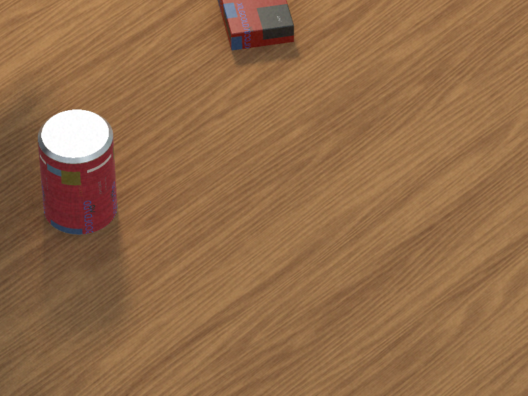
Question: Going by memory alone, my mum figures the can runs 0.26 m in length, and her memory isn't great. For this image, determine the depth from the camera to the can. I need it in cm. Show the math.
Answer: Real size ≈ 12.6 cm
Edge pixels: (73, 110), (81, 234)
Apparent size = √((81 - 73)² + (234 - 110)²) = 124 px
Focal length ≈ 2810 px
Depth = focal length × real size / apparent size = 2810 × 12.6 / 124 = 285.5 cm
